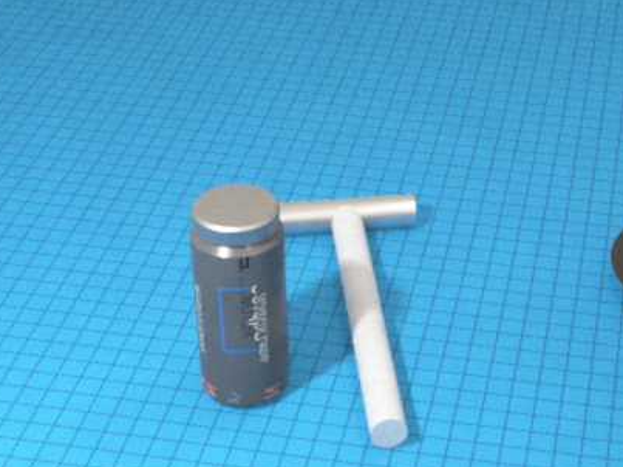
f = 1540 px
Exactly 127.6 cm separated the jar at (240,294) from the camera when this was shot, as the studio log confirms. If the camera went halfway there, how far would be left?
63.8 cm
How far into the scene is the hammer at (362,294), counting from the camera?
143.3 cm
